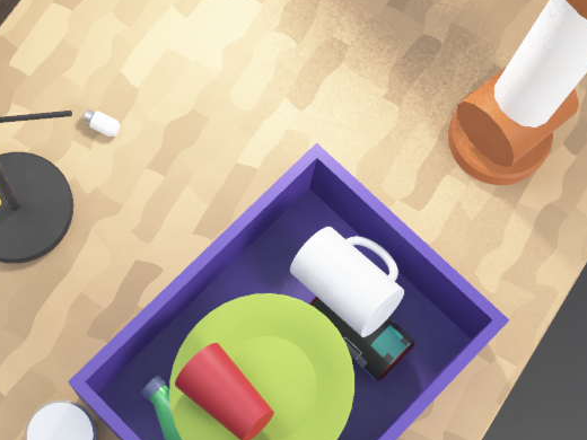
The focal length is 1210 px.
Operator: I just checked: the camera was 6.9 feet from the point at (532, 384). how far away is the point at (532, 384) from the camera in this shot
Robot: 6.9 feet.
